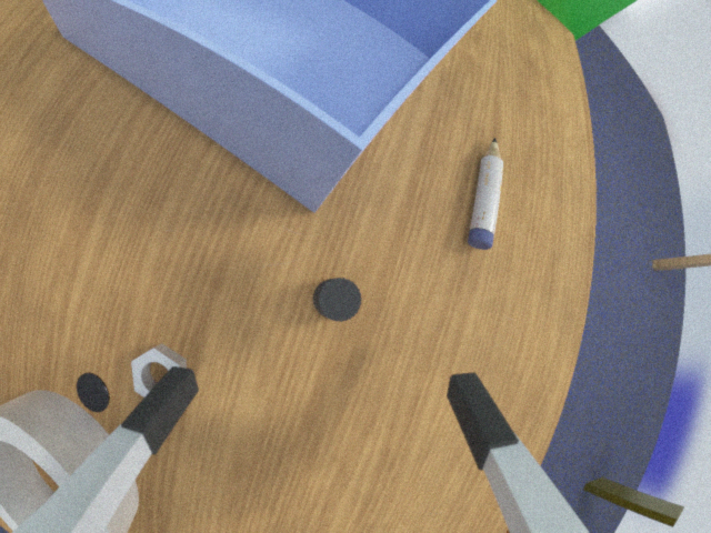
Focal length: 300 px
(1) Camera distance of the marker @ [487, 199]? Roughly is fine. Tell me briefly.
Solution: 18cm or so.
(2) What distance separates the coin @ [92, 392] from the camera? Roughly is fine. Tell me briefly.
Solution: The camera is 11cm from the coin @ [92, 392].
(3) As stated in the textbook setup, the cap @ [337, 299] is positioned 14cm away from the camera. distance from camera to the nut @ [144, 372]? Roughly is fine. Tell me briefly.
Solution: The camera is 12cm from the nut @ [144, 372].
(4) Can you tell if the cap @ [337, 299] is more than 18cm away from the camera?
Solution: no
